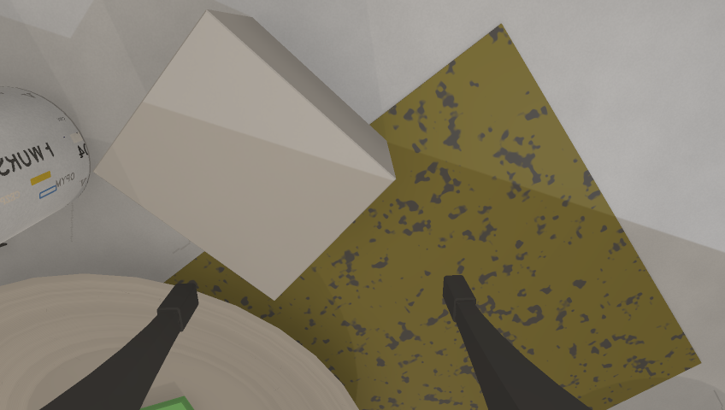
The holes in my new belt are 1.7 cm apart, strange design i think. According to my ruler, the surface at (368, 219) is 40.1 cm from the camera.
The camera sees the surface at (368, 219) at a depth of 40.1 cm.
